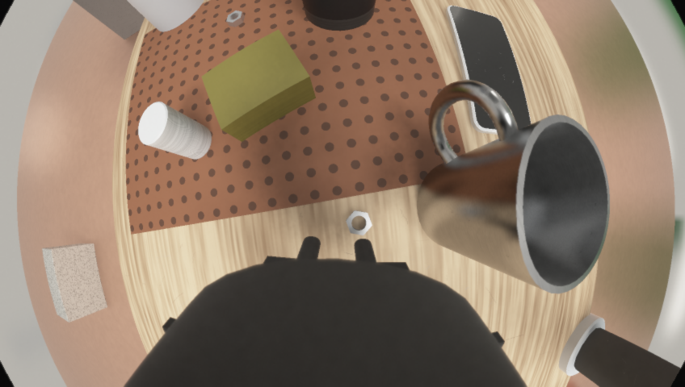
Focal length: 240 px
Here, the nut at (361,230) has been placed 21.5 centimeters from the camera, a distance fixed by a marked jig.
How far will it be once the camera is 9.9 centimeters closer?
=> 11.6 centimeters
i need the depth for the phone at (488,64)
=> 22.1 centimeters
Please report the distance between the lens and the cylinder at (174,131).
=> 16.6 centimeters
